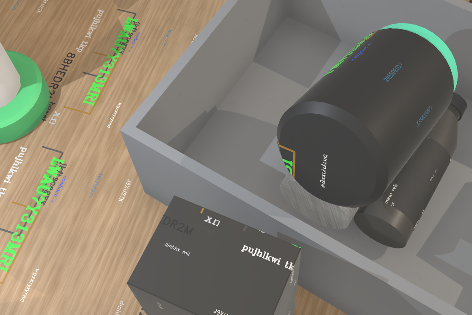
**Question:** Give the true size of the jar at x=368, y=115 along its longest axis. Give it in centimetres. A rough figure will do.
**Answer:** approximately 16 cm

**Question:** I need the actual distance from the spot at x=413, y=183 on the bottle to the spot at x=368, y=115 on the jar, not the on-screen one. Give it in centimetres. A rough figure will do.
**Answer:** approximately 15 cm

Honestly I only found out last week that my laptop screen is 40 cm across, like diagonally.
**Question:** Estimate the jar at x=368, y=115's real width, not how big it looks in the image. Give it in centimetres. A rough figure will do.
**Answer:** approximately 9 cm

